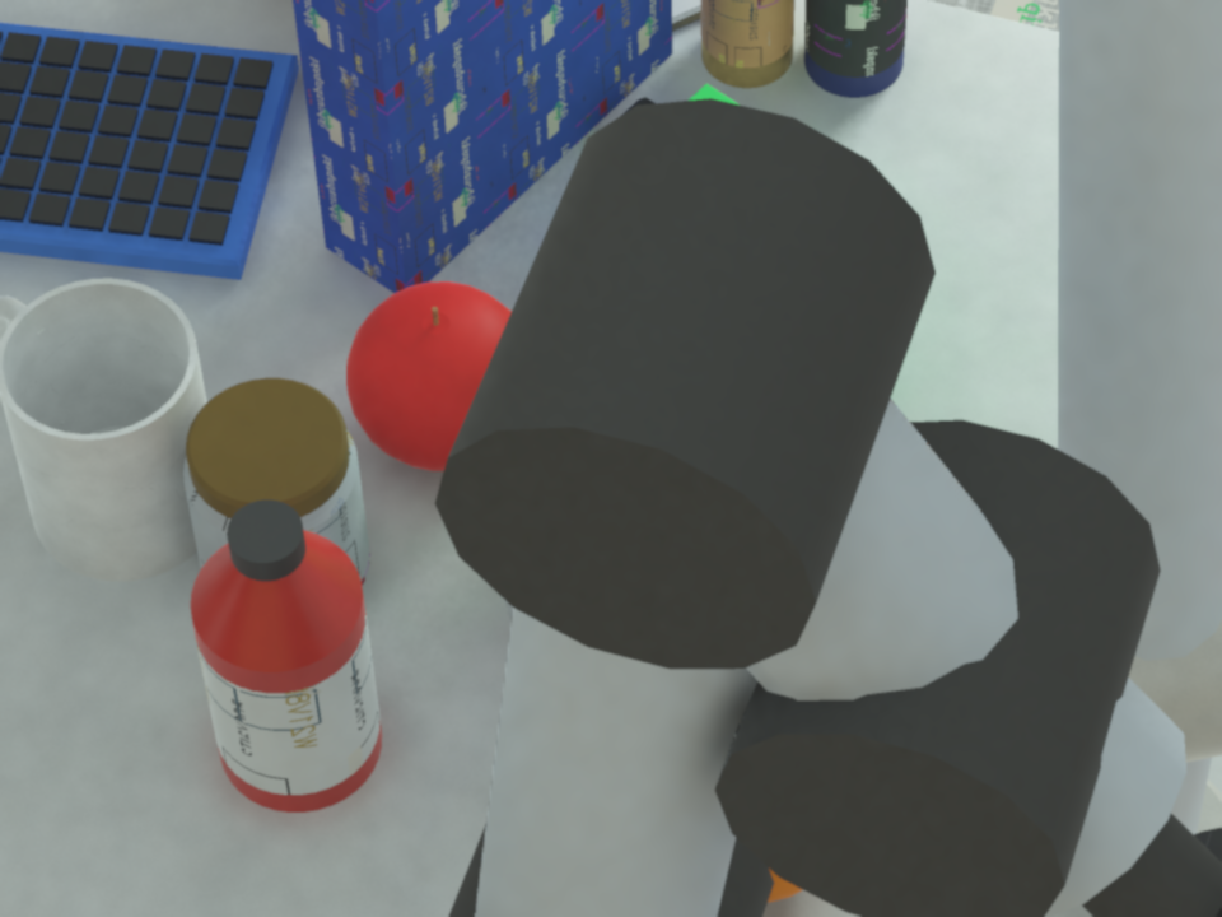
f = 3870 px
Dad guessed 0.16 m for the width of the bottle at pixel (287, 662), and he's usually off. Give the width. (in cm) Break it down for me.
Depth ≈ 156.0 cm
Edge pixels: (203, 669), (370, 641)
Size in pixels = √((370 - 203)² + (669 - 641)²) = 169 px
True size = depth × size in pixels / focal length = 156.0 × 169 / 3870 = 6.8 cm
